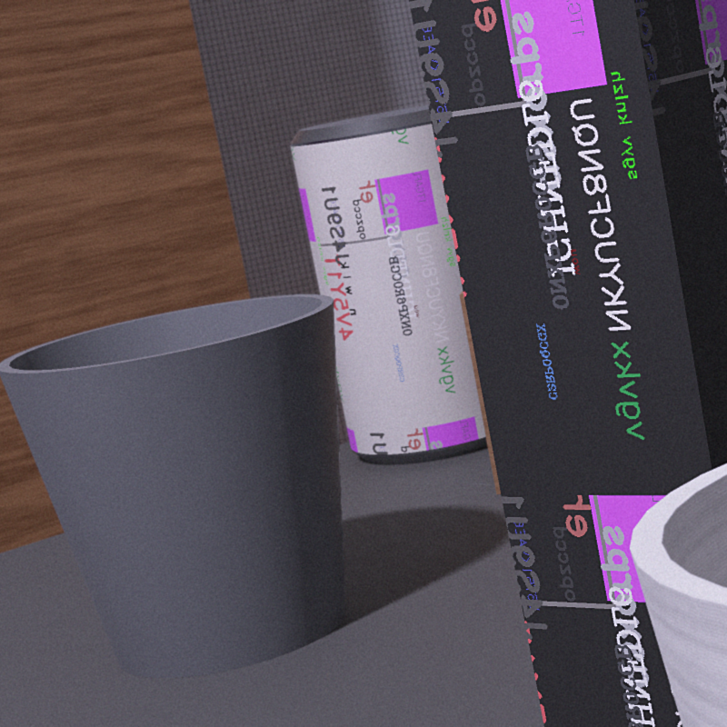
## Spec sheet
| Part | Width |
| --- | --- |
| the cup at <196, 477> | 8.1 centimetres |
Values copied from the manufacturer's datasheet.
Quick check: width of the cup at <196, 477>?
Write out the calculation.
Physical size ~ 8.1 cm (from the question)
So the width is 8.1 cm.
